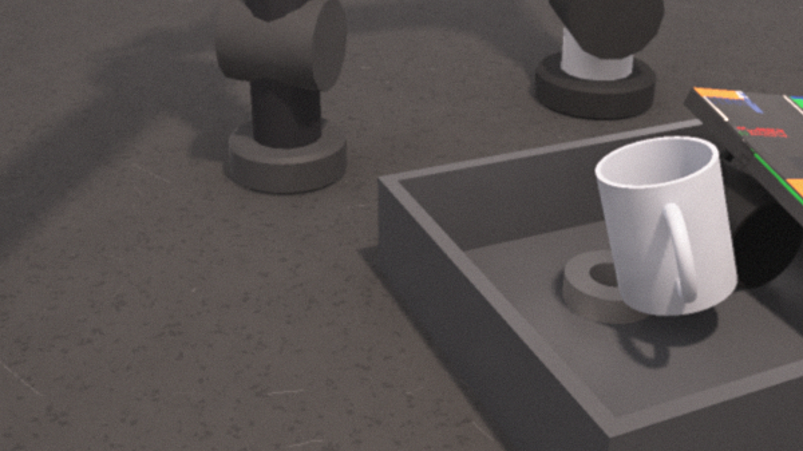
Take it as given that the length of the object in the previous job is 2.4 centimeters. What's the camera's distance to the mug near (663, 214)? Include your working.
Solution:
True size ≈ 11.9 cm
Edge pixels: (653, 140), (682, 313)
Size in pixels = √((682 - 653)² + (313 - 140)²) = 175 px
Focal length ≈ 980 px
Distance from the camera = focal length × true size / size in pixels = 980 × 11.9 / 175 = 66.6 cm
